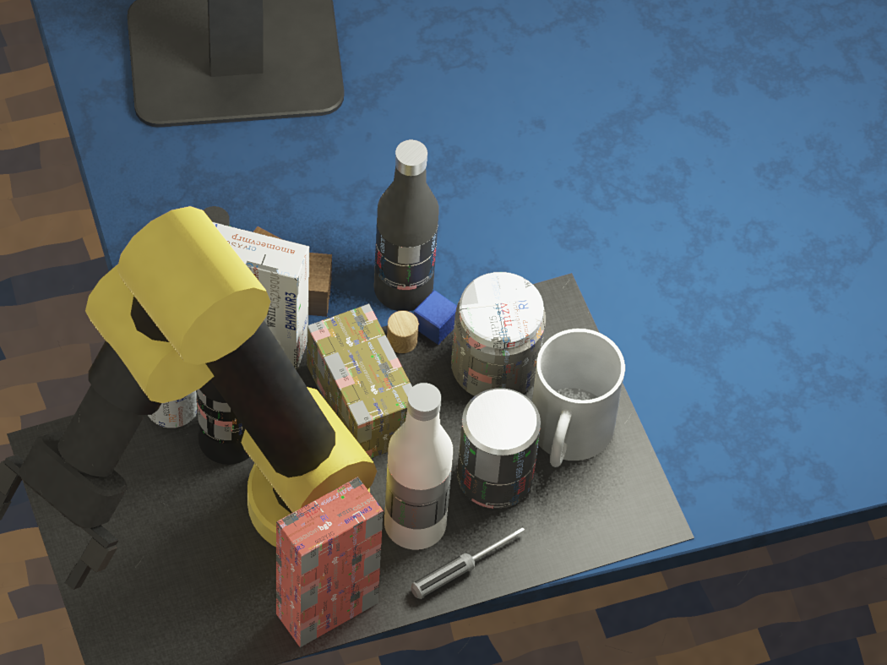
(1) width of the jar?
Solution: Around 0.09 metres.
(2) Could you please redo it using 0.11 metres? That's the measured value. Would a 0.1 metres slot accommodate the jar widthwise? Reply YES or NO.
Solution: NO.
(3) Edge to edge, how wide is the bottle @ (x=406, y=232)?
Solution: Around 0.07 metres.
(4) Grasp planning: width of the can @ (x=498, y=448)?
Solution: Around 0.09 metres.
